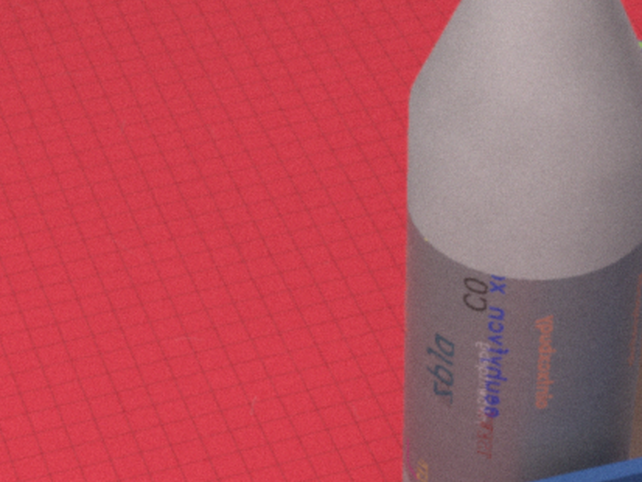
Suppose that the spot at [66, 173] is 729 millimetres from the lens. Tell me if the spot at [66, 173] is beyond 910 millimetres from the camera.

nope

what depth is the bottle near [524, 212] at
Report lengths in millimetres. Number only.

511

